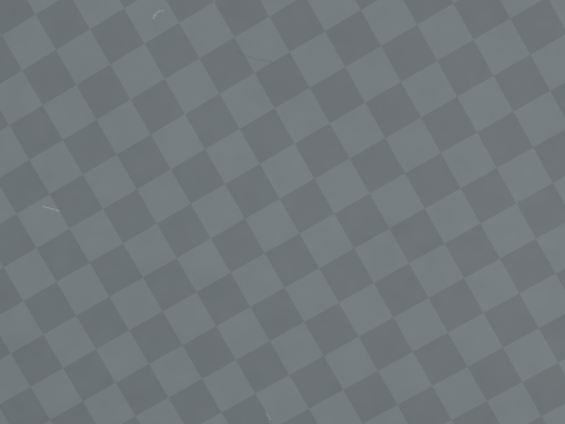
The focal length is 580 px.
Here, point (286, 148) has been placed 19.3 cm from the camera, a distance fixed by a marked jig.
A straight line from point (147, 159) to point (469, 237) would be 10.9 cm long.
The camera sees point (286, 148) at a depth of 19.3 cm.
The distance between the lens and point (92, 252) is 19.4 cm.
